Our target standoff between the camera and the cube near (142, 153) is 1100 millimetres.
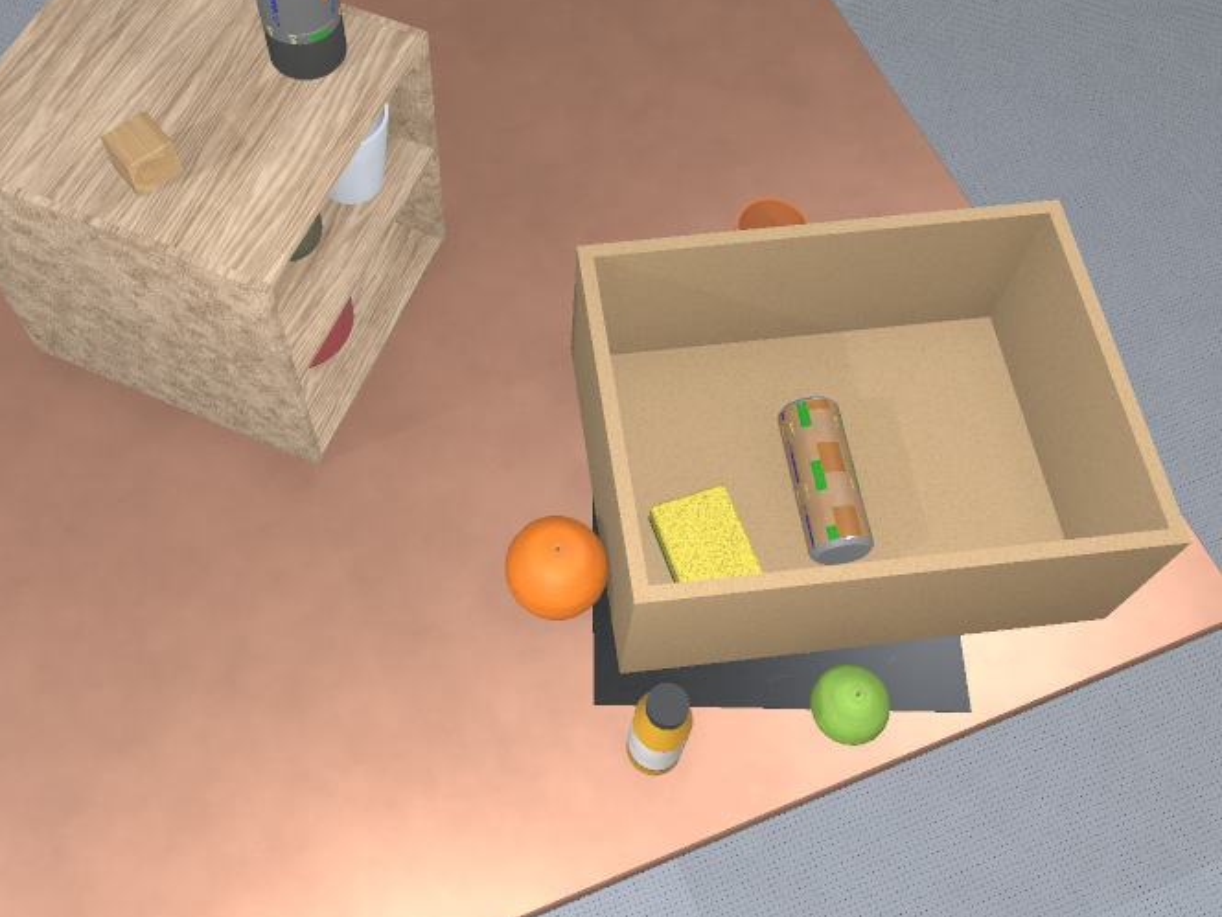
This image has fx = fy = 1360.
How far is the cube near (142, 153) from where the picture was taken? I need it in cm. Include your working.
Real size ≈ 4.1 cm
Edge pixels: (116, 169), (167, 139)
Size in pixels = √((167 − 116)² + (169 − 139)²) = 59 px
Distance = focal length × real size ÷ size in pixels = 1360 × 4.1 ÷ 59 = 94.5 cm
